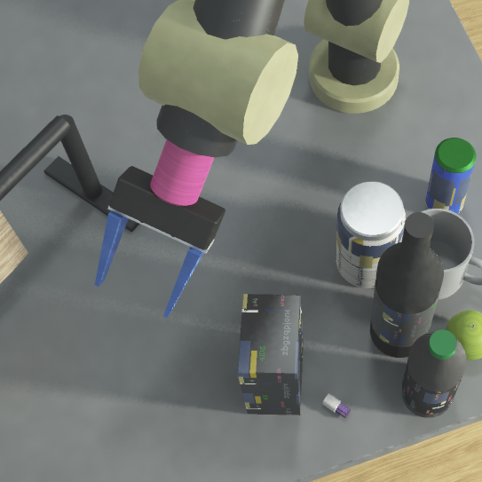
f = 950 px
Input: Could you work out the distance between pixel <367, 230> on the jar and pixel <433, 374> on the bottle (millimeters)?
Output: roughly 189 millimeters
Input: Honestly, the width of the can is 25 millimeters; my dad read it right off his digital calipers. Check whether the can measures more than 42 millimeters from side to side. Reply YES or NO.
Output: NO
